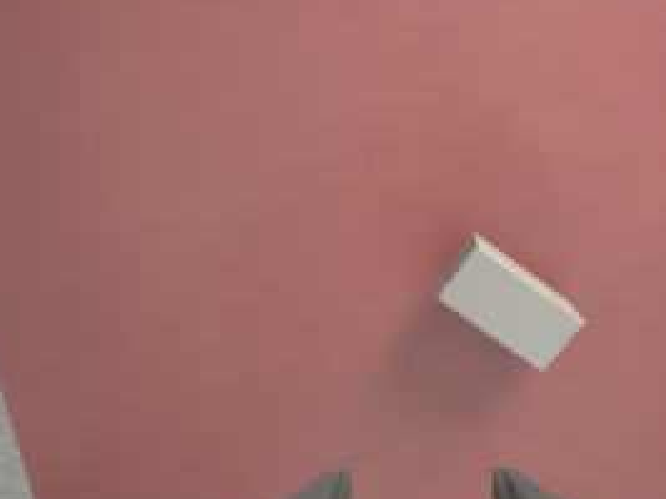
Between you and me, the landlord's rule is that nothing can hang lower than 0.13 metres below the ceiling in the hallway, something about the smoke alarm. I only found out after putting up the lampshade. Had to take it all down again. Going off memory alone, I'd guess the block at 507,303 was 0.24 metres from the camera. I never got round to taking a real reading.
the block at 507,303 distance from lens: 0.201 metres
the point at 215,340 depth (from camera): 0.255 metres
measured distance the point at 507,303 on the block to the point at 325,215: 0.081 metres
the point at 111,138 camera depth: 0.245 metres
